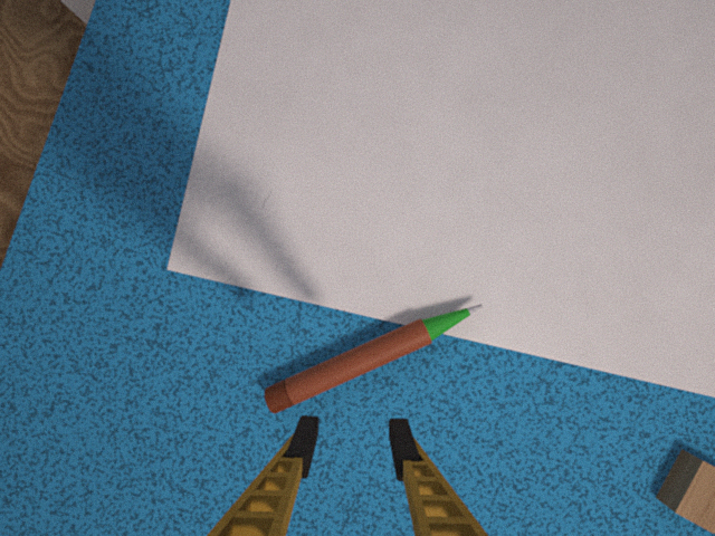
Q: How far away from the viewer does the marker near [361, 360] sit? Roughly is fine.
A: Roughly 0.21 m.
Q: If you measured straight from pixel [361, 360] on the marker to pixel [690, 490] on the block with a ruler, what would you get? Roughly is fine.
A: Roughly 0.21 m.
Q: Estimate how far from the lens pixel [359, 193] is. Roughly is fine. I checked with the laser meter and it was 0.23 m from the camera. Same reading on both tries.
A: 0.23 m.
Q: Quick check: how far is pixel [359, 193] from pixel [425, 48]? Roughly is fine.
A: Roughly 0.1 m.
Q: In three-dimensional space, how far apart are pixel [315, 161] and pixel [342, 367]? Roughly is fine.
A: Roughly 0.13 m.
